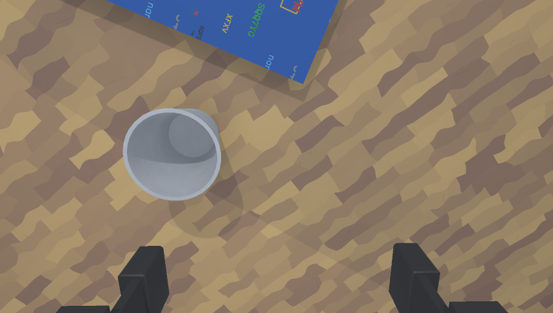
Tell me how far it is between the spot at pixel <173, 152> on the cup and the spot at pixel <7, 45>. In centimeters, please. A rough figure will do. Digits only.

17

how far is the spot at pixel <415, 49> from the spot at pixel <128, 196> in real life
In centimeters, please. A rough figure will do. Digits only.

32

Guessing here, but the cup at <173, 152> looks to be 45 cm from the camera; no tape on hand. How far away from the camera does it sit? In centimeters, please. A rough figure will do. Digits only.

31

